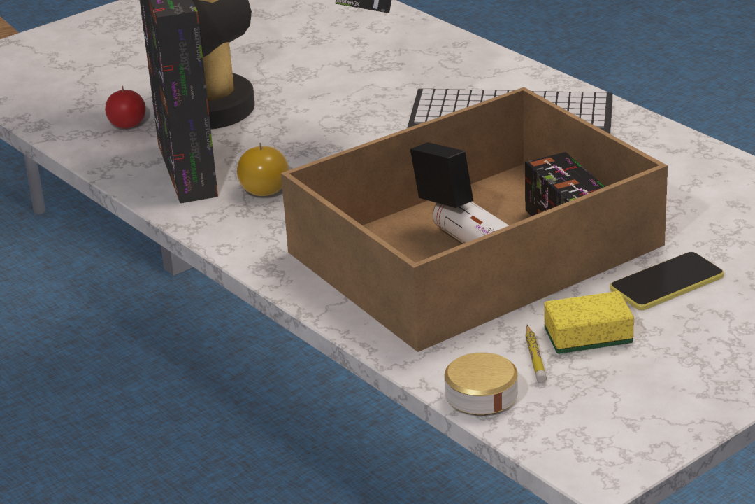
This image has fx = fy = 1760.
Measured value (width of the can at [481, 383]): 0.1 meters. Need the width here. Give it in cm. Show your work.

Real size ≈ 10.0 cm (your figure)
There's nothing to calculate: the width is 10.0 cm.
